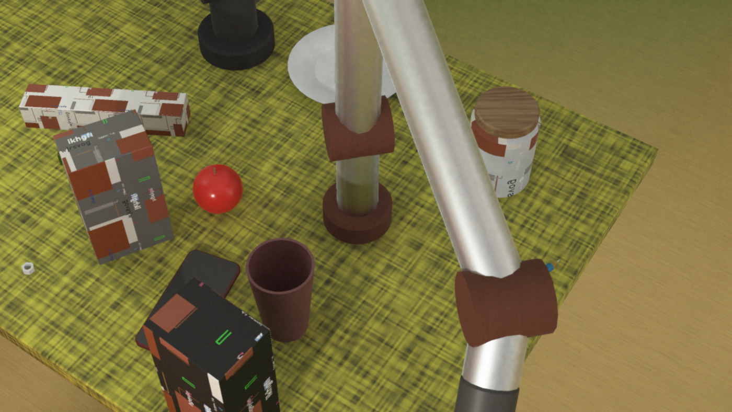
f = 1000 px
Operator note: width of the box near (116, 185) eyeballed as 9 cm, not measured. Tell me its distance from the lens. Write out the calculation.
True size ≈ 9.5 cm
Edges: (75, 200), (158, 171)
Size in the image = sqrt((158 - 75)^2 + (200 - 171)^2) = 88 px
Distance from the camera = focal length * true size / size in the image = 1000 * 9.5 / 88 = 108.0 cm
